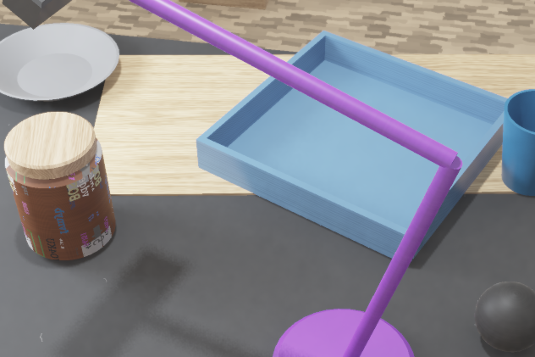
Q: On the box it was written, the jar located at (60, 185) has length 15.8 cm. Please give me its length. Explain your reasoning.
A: Real size = 15.8 cm (your figure)
Answer: 15.8 cm
